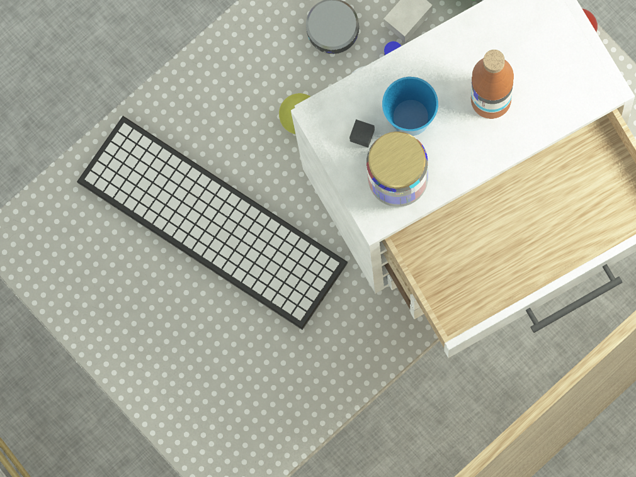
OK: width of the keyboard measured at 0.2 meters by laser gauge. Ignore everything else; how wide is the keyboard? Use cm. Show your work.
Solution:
Real size = 20.0 cm (as stated)
So the width is 20.0 cm.
